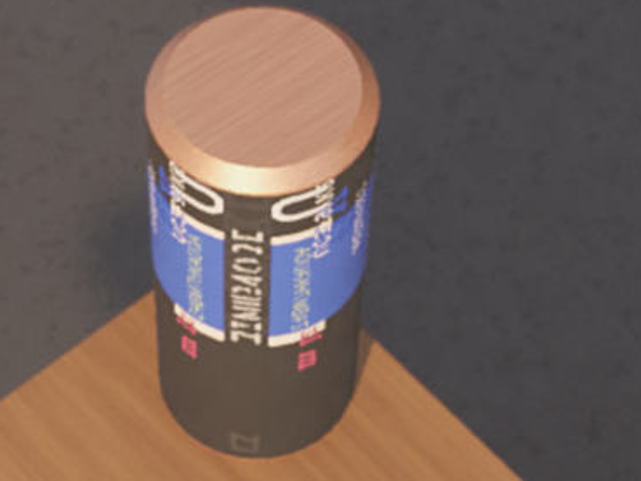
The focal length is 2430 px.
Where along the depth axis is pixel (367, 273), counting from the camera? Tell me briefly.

Looks like 1536 mm.

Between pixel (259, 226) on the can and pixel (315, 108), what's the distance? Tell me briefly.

Looks like 29 mm.

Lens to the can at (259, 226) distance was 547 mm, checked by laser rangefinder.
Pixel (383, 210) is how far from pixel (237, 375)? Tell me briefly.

Straight line: 960 mm.

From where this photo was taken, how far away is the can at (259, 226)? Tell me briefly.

The camera is 547 mm from the can at (259, 226).

